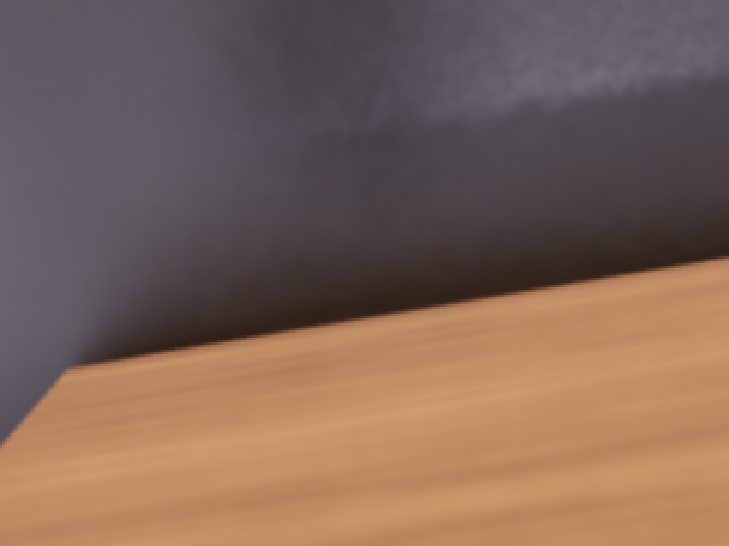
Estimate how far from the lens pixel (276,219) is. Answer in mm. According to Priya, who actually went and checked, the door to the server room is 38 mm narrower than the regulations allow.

107 mm

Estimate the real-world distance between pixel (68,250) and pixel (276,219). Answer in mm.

22 mm

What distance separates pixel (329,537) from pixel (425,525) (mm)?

6 mm

